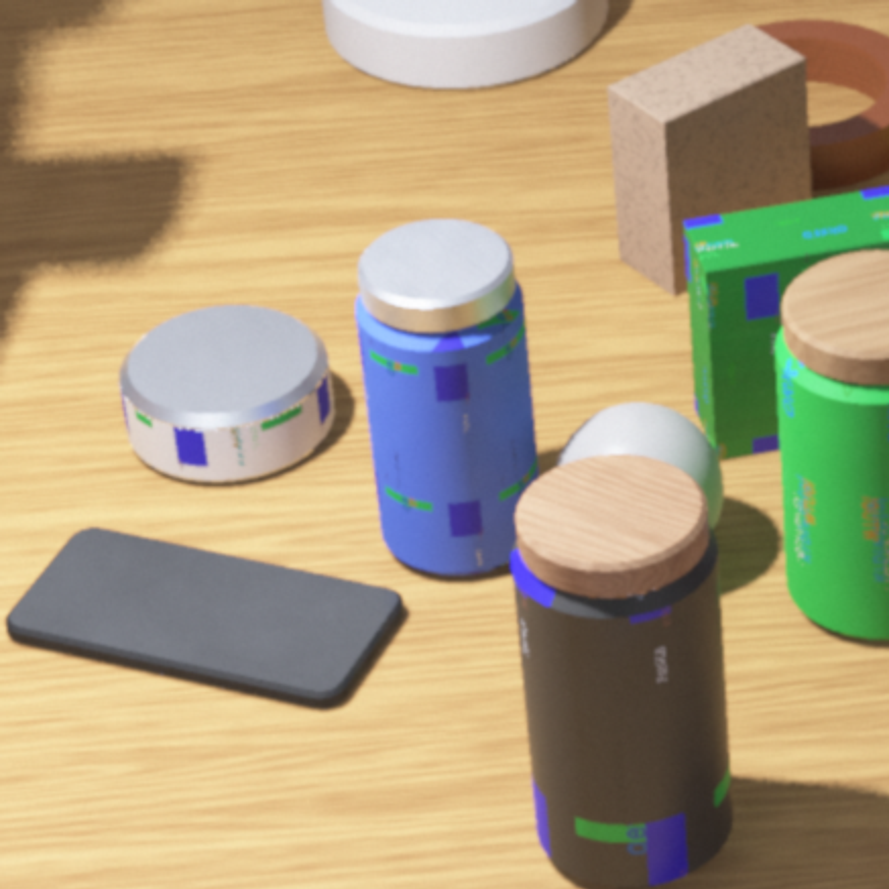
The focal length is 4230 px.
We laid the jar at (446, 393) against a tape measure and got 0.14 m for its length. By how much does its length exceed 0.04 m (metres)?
0.1 m

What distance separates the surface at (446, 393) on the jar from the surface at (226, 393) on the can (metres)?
0.14 m

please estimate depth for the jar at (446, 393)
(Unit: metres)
1.6 m

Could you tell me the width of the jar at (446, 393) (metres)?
0.06 m

